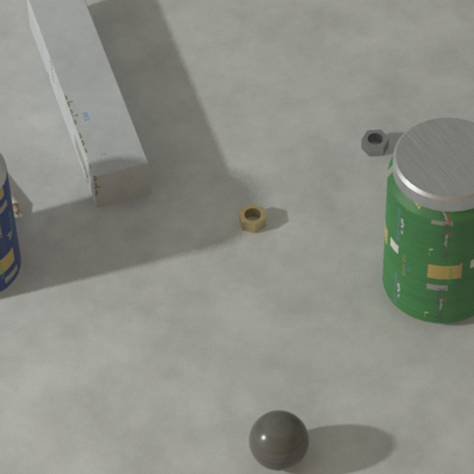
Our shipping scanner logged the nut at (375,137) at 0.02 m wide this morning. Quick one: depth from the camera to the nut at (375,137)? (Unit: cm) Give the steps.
True span ≈ 2.0 cm, as given
Opposite edges: (361, 142), (388, 142)
Span in pixels = 388 - 361 = 27 px
Focal length ≈ 2180 px
Depth = focal length · true span / span in pixels = 2180 · 2.0 / 27 = 161.5 cm
